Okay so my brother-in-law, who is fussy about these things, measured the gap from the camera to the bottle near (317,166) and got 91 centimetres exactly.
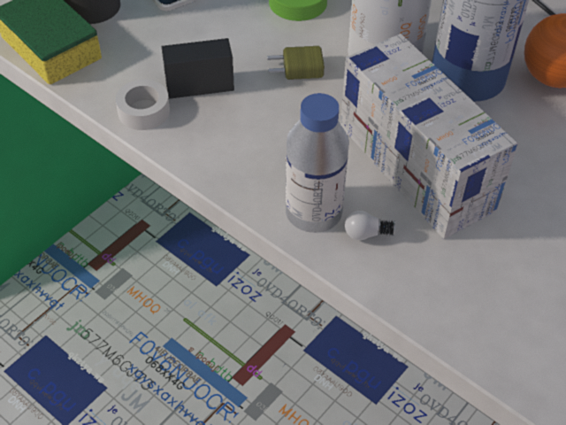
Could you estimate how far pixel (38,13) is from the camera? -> 115.5 centimetres
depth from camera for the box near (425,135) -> 93.6 centimetres
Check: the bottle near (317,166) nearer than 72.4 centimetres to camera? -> no
